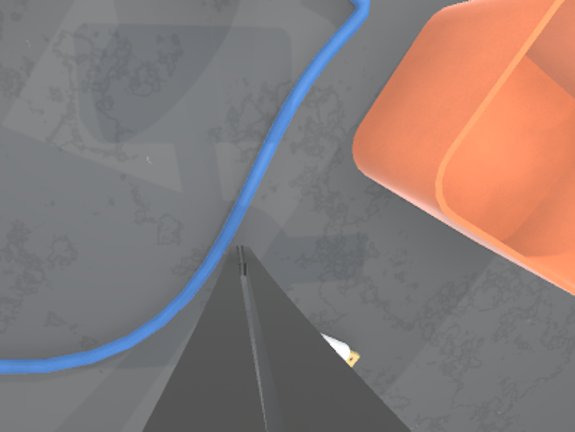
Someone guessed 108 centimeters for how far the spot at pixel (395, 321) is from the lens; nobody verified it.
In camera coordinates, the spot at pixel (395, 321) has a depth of 23 centimeters.
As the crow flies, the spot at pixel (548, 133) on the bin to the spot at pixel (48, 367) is 28 centimeters.
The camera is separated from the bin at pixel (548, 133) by 21 centimeters.
